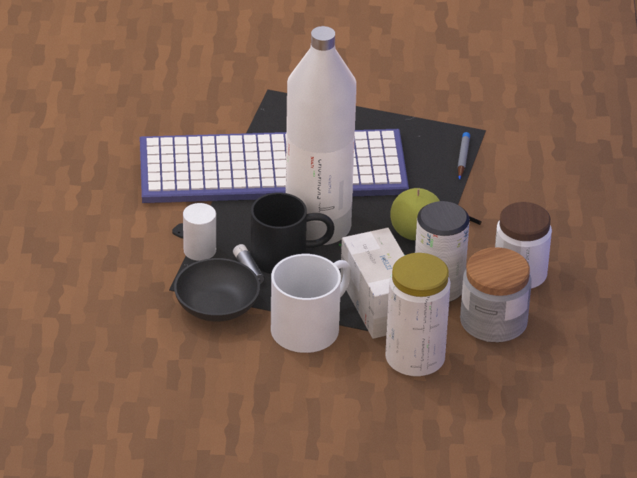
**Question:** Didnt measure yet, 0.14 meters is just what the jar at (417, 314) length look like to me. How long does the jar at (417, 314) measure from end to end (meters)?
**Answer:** 0.16 metres.

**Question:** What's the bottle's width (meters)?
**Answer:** 0.09 metres.

